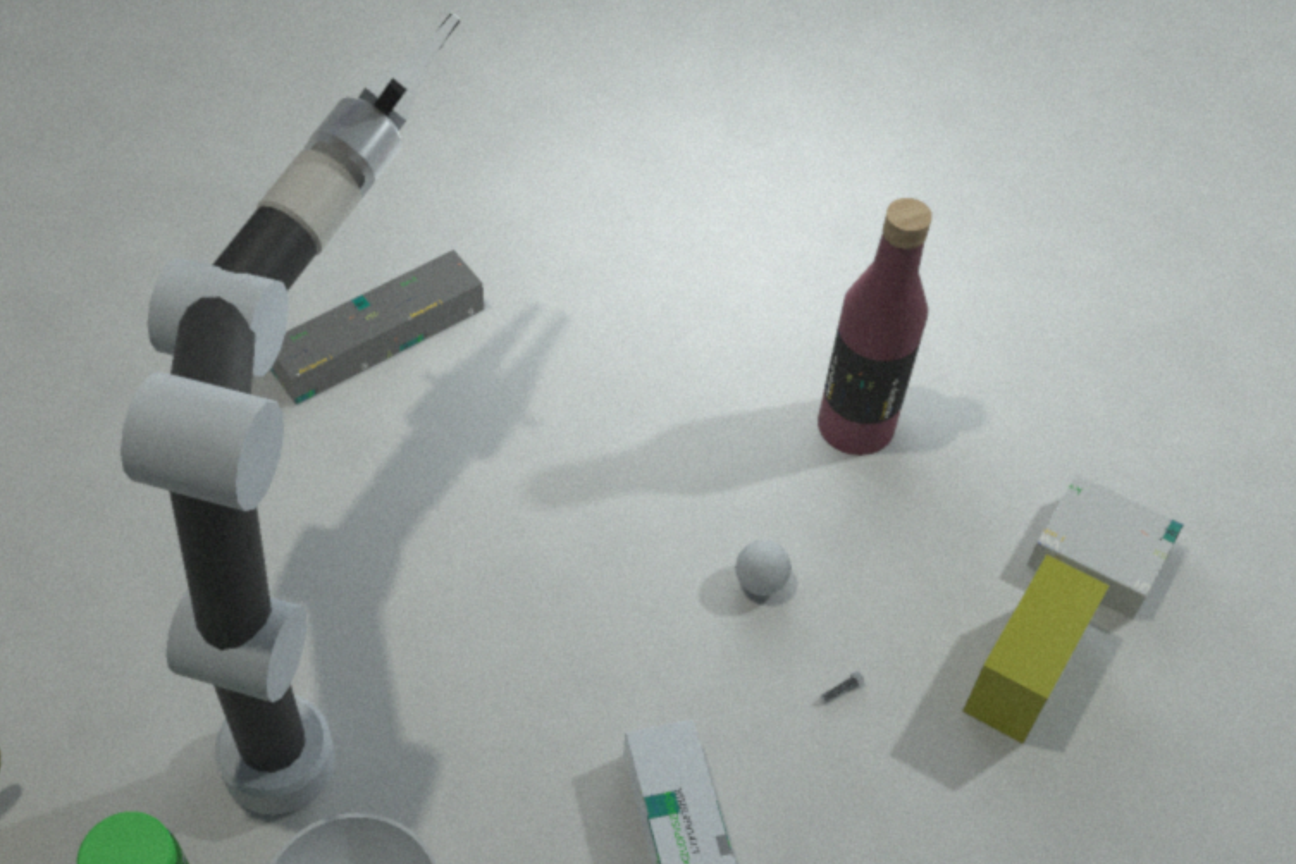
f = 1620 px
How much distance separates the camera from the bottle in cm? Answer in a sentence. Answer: The camera is separated from the bottle by 112.7 centimetres.
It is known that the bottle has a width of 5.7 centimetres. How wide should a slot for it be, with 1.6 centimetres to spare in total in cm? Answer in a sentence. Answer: That comes to 7.3 centimetres.
